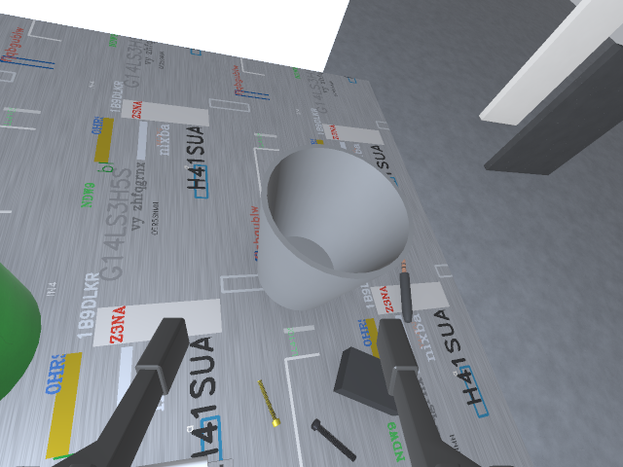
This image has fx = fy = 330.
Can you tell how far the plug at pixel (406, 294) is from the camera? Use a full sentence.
The plug at pixel (406, 294) has a depth from the camera of 25.6 centimetres.
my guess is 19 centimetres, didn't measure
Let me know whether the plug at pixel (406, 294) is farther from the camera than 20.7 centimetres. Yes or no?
Yes.
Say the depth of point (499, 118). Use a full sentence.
The range from the camera to point (499, 118) is 176.1 centimetres.
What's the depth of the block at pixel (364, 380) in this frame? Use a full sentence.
The block at pixel (364, 380) sits 20.3 centimetres from the camera.
